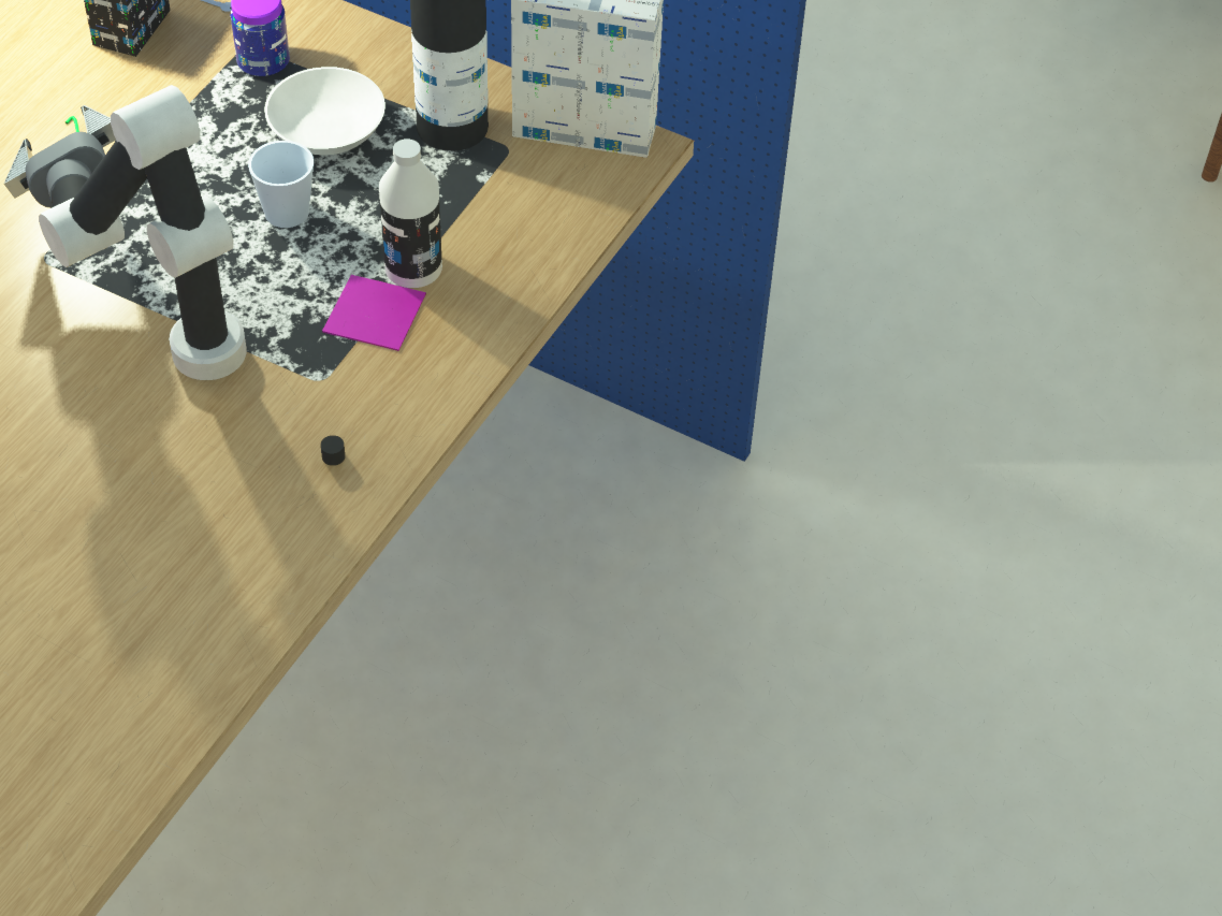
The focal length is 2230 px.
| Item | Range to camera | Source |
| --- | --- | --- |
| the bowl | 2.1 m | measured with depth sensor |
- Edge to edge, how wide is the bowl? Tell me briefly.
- 0.1 m
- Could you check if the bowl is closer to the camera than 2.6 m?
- yes
